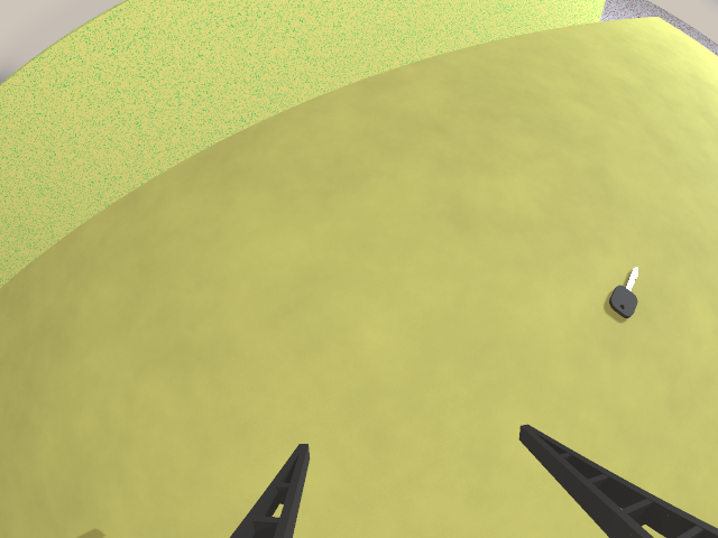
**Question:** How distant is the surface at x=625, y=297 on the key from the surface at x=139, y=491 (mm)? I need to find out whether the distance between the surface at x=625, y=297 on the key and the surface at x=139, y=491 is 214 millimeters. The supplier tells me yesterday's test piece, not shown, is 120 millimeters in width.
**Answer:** 371

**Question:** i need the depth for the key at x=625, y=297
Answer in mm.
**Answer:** 223

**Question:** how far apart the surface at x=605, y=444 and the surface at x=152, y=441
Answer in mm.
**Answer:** 299

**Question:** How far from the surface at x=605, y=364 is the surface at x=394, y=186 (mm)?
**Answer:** 211

